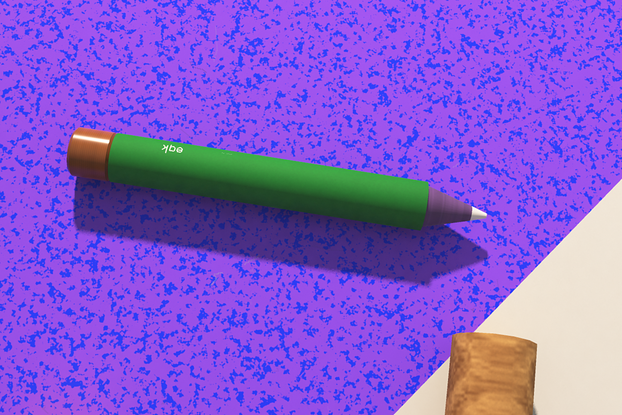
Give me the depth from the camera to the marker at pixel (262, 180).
roughly 0.266 m
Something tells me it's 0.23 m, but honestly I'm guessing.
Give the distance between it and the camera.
roughly 0.266 m
